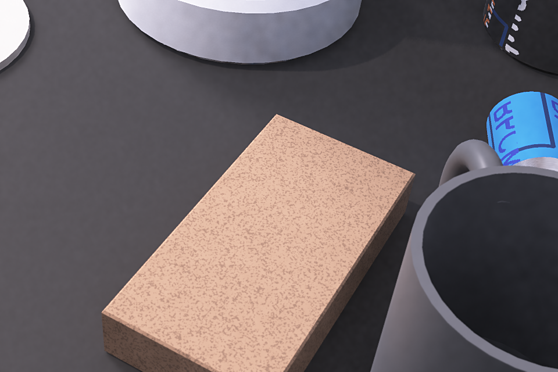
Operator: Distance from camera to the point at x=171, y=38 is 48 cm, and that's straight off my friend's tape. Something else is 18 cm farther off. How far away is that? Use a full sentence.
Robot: Going by the figure you gave, it's 66 cm.
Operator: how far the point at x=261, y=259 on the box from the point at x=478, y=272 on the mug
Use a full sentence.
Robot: The direct distance between the point at x=261, y=259 on the box and the point at x=478, y=272 on the mug works out to 8.4 cm.
